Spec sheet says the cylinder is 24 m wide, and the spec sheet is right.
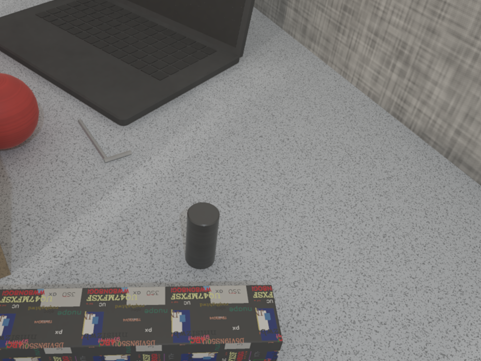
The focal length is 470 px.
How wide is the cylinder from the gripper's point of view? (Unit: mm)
Roughly 24 millimeters. The 24 m figure must have the wrong number or unit.
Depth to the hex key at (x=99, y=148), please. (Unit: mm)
496 millimeters
